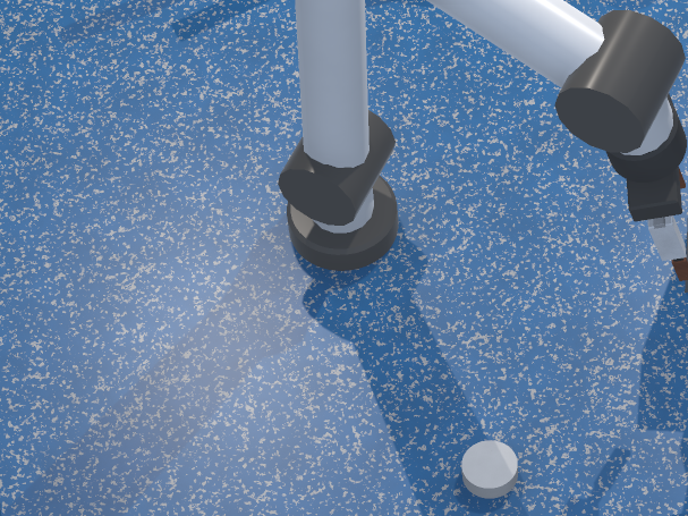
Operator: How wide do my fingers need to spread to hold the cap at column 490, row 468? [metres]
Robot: 0.05
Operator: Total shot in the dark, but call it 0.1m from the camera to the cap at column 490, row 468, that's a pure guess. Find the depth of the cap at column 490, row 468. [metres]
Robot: 3.23
